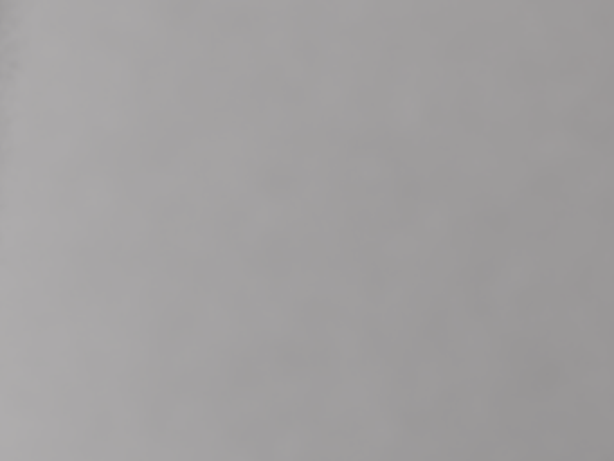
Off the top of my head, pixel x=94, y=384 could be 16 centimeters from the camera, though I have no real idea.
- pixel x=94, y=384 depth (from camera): 14 centimeters
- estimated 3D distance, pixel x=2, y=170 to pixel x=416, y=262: 6 centimeters
